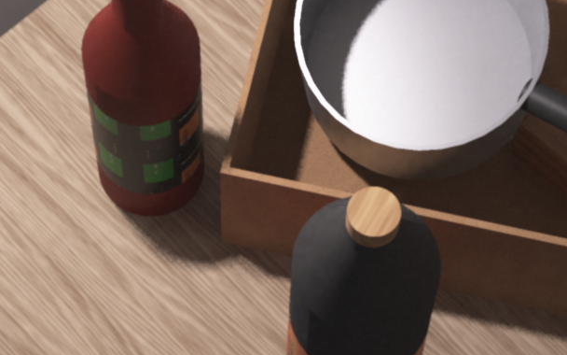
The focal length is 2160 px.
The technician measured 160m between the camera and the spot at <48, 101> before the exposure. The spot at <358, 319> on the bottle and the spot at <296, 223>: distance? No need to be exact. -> Estimated: 0.2m.
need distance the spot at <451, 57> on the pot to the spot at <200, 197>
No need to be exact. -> They're about 0.2m apart.
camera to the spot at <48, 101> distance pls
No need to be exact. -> It looks closer to 1.6m, so I'd double-check that 160m.
